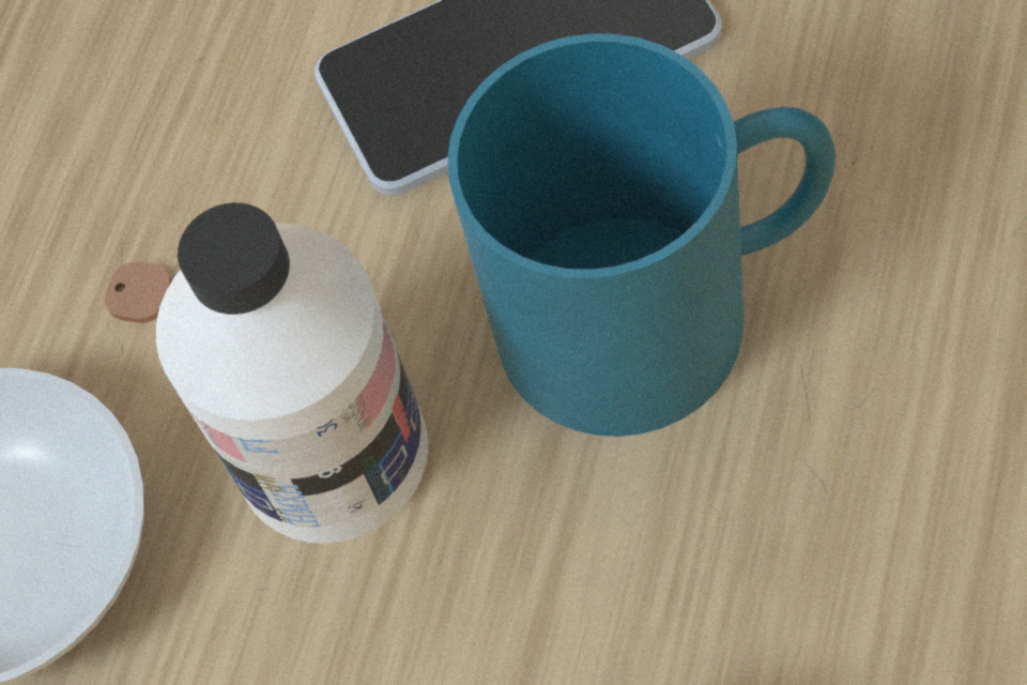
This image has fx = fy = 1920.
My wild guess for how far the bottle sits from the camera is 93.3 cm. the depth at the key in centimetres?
About 71.3 cm

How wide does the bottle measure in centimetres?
About 6.6 cm

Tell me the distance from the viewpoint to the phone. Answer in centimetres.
About 73.9 cm

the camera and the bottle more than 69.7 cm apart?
Nope

